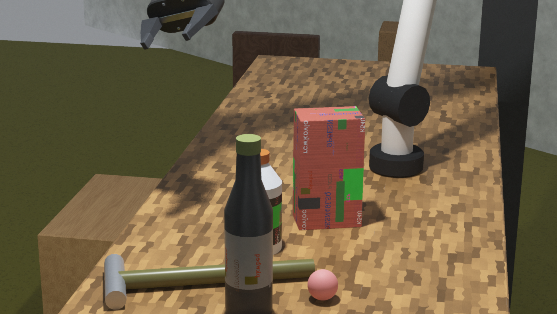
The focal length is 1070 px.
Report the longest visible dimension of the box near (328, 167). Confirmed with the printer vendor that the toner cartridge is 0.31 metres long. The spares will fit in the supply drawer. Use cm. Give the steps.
Distance from the camera ≈ 158.6 cm
Edge pixels: (328, 228), (329, 107)
Apparent size = √((329 - 328)² + (228 - 107)²) = 121 px
Physical size = distance from the camera × apparent size / focal length = 158.6 × 121 / 1070 = 17.9 cm
